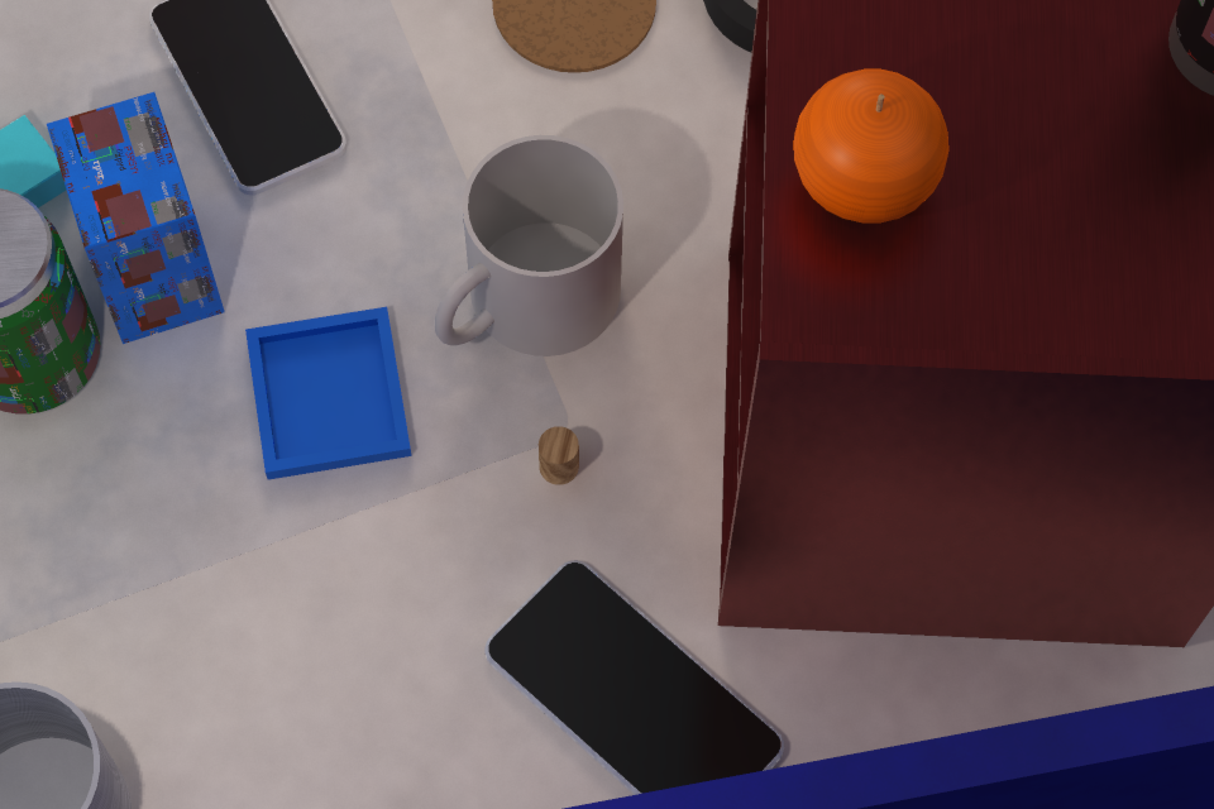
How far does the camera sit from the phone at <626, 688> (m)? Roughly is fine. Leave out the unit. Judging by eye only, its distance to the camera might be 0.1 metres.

1.3

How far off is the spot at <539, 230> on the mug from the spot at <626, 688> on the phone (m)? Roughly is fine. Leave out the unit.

0.3

